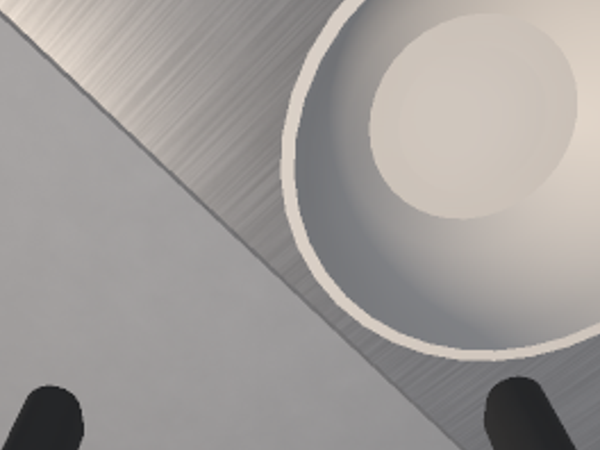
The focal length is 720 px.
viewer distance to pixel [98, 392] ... 1161 mm
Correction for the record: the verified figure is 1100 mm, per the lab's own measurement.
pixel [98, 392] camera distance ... 1100 mm
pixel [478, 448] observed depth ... 229 mm
